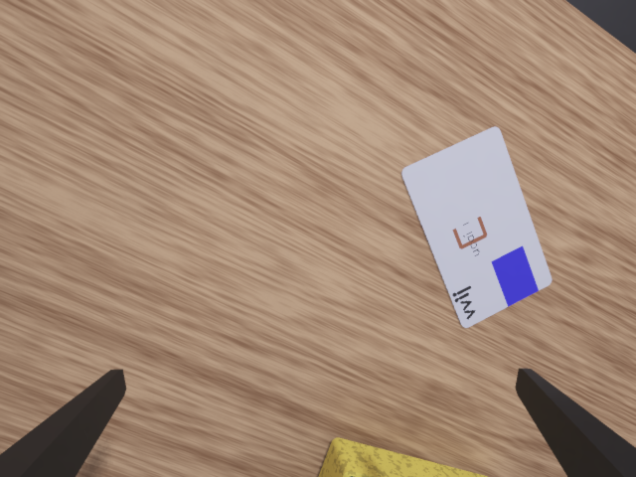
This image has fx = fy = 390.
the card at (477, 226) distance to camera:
189 mm.
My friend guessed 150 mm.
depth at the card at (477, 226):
189 mm.
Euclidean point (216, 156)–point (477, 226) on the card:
127 mm.
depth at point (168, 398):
173 mm.
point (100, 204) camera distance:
160 mm.
